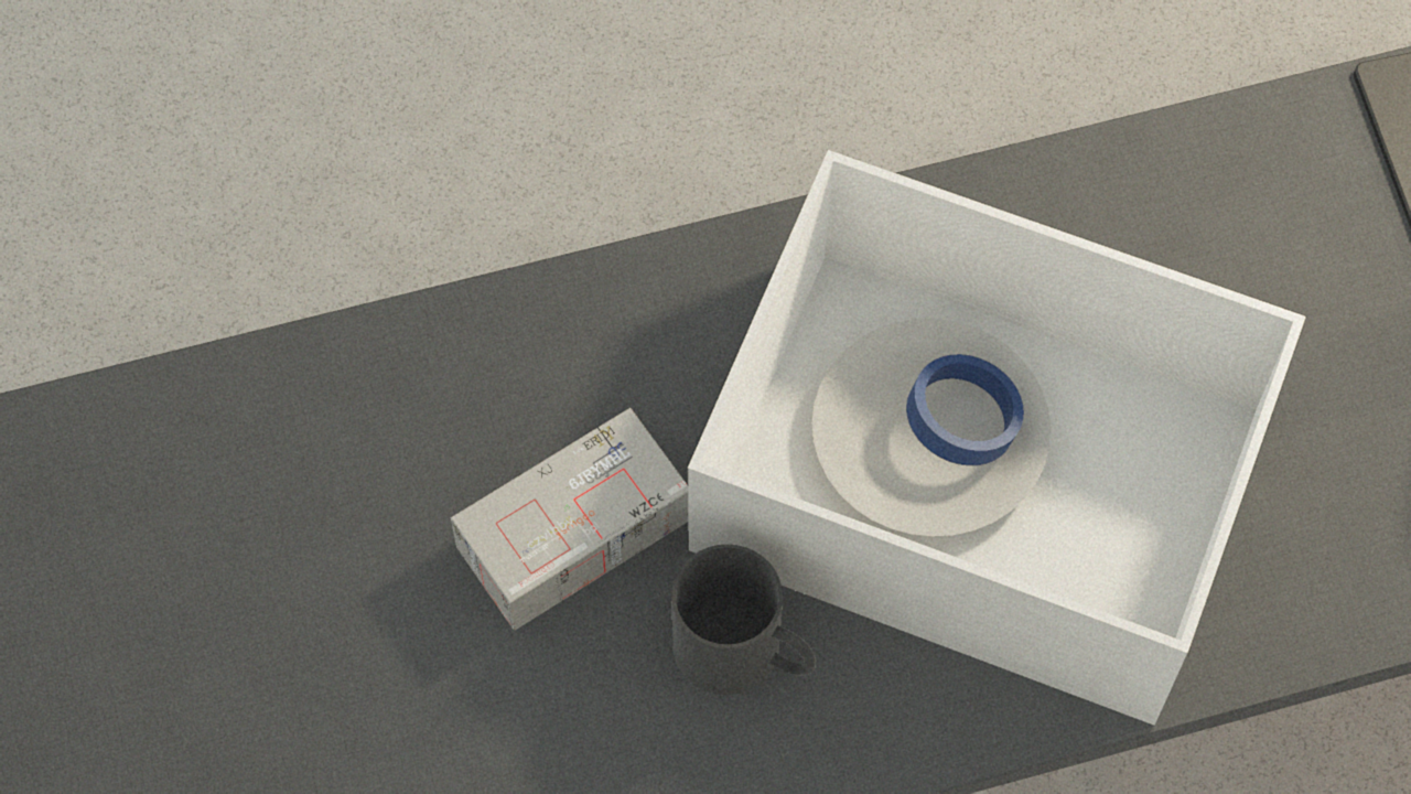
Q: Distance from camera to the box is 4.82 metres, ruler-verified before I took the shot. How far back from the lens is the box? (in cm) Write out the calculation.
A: Depth = 482.0 cm (given)
Answer: 482.0 cm
